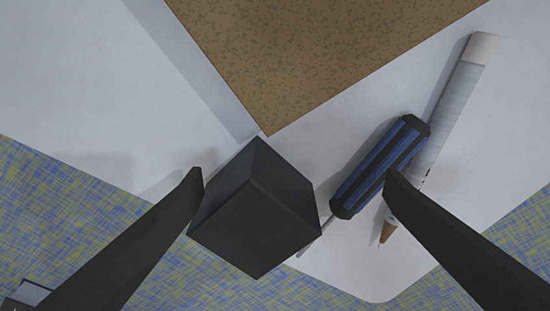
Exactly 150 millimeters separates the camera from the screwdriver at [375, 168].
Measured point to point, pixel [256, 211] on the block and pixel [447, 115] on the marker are 109 millimeters apart.
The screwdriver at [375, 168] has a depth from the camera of 150 millimeters.
